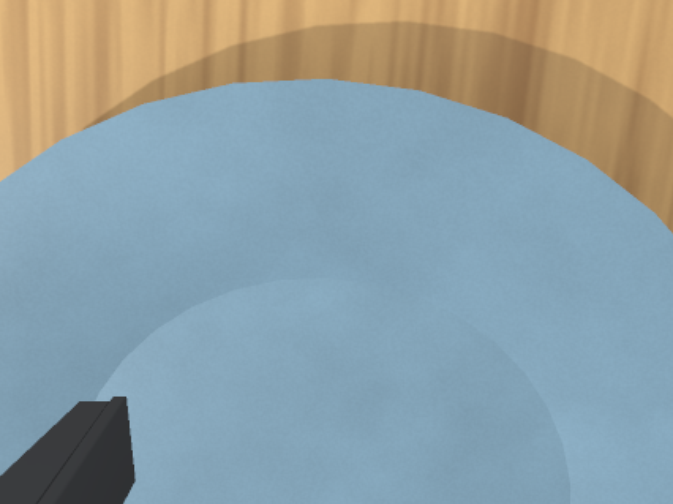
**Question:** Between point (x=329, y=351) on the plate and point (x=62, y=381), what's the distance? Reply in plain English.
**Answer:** Between point (x=329, y=351) on the plate and point (x=62, y=381), the distance is 6.6 centimetres.

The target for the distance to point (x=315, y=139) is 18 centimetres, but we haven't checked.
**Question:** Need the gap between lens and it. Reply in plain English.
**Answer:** The z-distance from the camera to point (x=315, y=139) is 16.4 centimetres.

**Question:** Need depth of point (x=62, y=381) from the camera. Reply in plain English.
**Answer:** Point (x=62, y=381) is at a depth of 19.4 centimetres.

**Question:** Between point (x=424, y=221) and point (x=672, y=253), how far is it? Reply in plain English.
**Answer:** The Euclidean distance from point (x=672, y=253) to point (x=424, y=221) measures 5.7 centimetres.

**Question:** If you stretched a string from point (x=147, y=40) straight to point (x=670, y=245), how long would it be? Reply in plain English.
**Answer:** A straight line from point (x=147, y=40) to point (x=670, y=245) would be 12.8 centimetres long.

